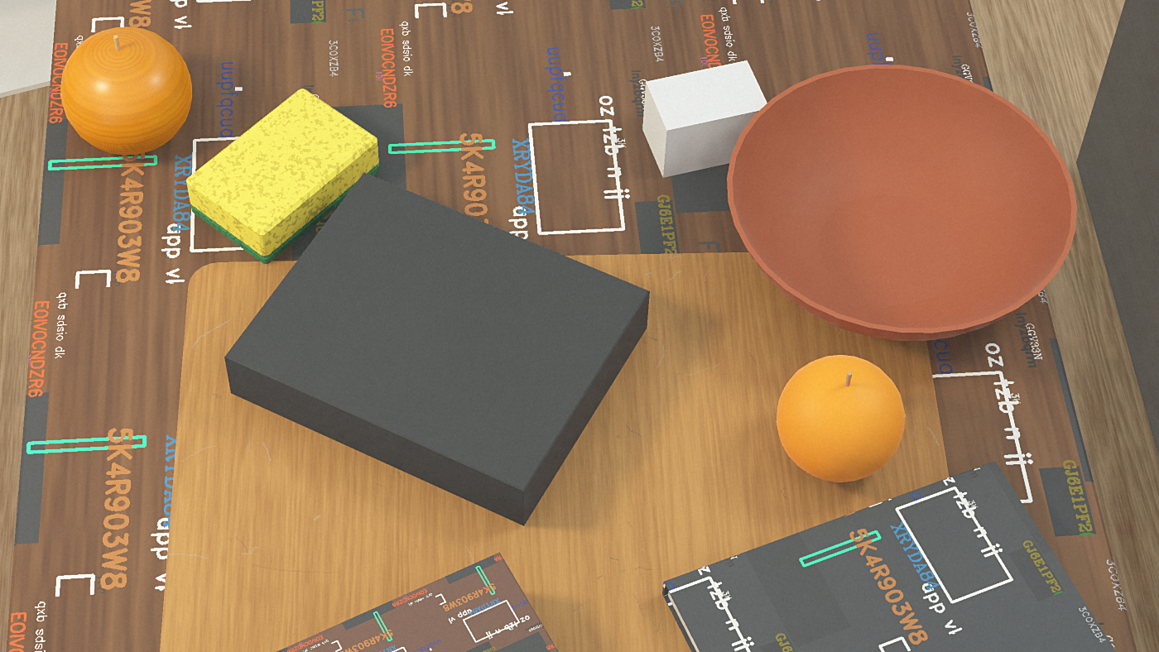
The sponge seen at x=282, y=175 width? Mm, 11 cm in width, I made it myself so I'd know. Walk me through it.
Physical size = 11.0 cm, as given
There's nothing to calculate: the width is 11.0 cm.
